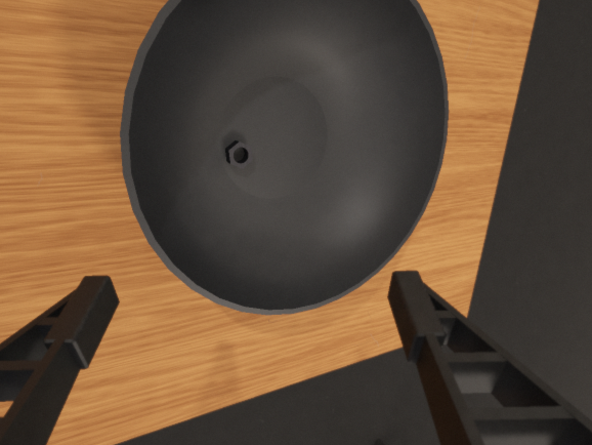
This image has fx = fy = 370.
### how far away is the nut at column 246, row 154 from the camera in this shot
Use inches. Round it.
8

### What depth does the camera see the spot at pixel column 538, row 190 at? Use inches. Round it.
82

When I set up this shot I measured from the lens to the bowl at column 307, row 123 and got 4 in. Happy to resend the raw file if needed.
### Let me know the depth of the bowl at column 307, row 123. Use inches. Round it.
4

